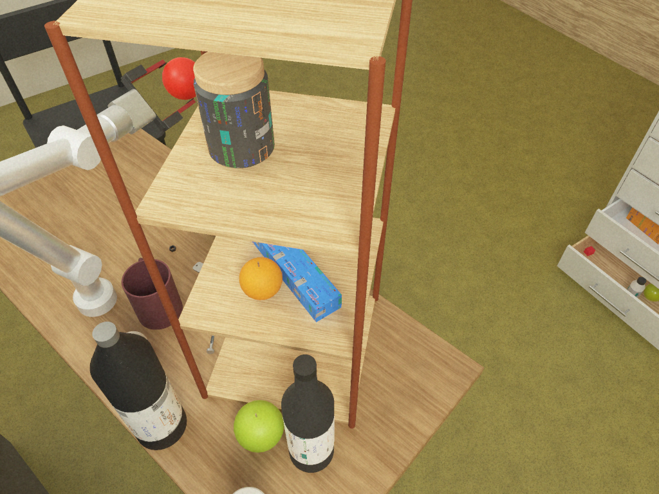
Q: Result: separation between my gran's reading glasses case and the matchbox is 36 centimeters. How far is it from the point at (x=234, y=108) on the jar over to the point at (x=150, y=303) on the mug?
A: 53 centimeters
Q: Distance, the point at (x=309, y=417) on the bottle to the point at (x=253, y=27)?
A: 51.3 centimeters
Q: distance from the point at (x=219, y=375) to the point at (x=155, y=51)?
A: 279.5 centimeters
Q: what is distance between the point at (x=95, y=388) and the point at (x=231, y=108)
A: 65.1 centimeters
